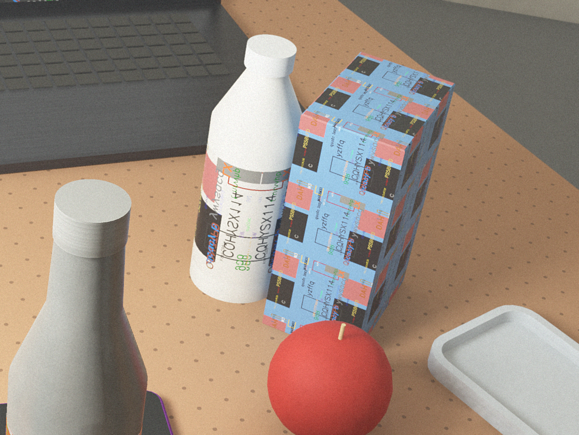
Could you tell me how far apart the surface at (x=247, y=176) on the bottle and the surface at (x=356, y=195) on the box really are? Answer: approximately 75 millimetres
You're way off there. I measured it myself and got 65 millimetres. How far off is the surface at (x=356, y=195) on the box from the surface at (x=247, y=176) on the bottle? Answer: 65 millimetres
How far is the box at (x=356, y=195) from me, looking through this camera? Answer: approximately 639 millimetres
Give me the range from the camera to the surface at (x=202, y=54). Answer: approximately 935 millimetres
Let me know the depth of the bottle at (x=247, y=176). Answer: approximately 669 millimetres
